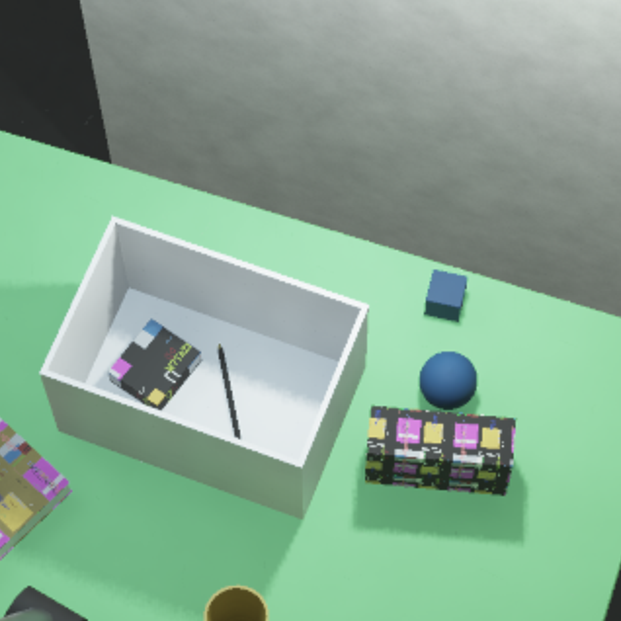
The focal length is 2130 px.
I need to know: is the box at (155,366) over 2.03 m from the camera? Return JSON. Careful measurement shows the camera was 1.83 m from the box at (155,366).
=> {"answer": false}
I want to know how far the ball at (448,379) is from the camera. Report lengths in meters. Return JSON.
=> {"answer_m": 1.8}
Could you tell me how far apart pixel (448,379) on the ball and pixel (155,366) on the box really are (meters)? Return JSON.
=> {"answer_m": 0.25}
